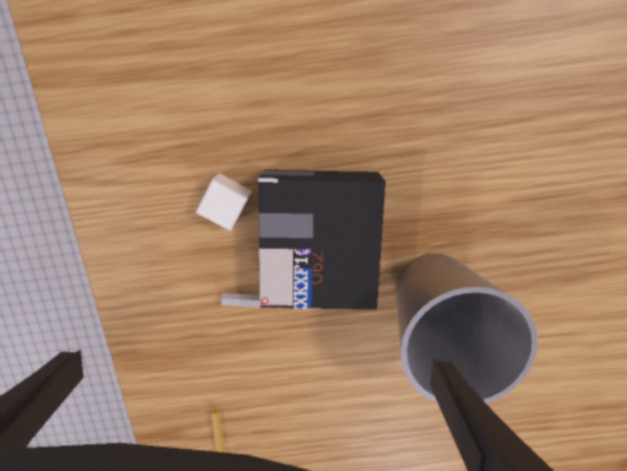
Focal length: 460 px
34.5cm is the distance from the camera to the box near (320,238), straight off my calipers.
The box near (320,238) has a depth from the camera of 34.5cm.
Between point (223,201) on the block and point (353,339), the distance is 17.2cm.
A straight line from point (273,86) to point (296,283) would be 15.2cm long.
